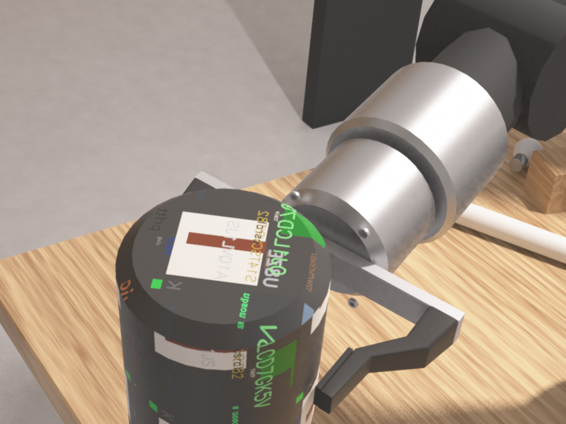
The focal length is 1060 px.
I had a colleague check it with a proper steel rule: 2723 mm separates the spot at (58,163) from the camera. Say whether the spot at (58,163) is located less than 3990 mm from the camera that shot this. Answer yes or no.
yes

